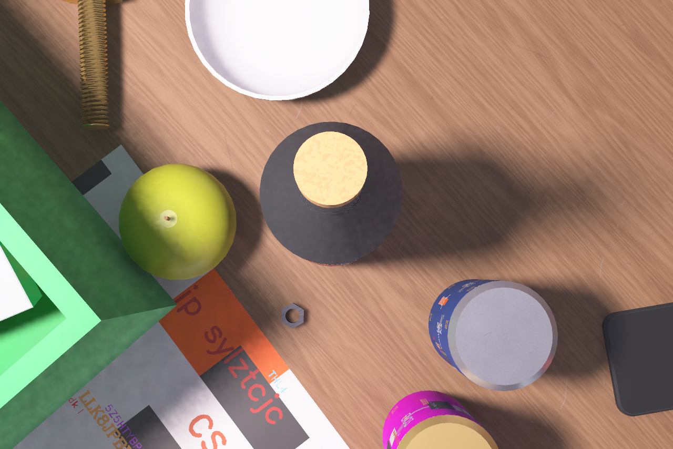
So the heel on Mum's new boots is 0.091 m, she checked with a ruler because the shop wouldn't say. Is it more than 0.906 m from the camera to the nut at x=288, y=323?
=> nope
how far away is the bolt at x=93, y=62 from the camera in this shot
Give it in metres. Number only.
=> 0.649
